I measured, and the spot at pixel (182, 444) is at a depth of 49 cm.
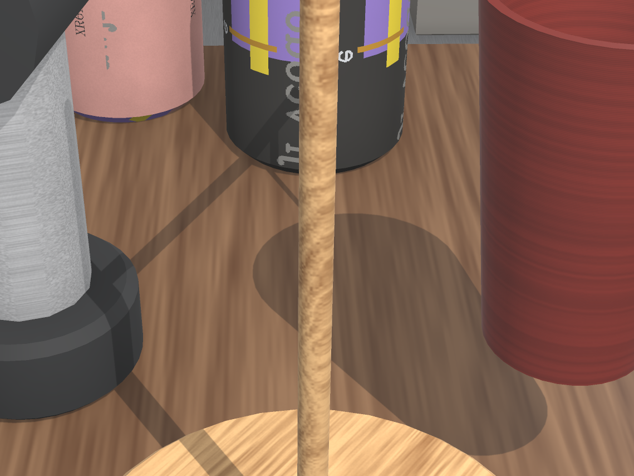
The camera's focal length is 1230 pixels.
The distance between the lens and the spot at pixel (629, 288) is 40.3 cm.
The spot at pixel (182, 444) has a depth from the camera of 49 cm.
